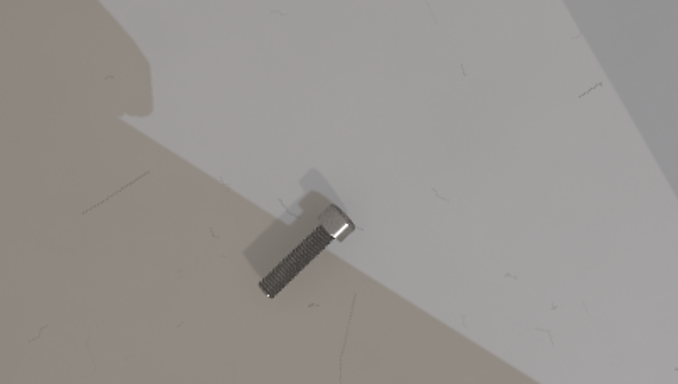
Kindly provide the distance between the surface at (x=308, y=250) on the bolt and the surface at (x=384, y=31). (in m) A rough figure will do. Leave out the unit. 0.06
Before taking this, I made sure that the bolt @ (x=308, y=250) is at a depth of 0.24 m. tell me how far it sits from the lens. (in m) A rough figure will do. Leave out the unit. 0.24
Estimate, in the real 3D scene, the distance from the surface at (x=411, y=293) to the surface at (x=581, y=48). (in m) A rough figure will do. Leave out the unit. 0.08
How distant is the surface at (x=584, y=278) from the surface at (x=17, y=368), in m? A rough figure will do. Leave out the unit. 0.16
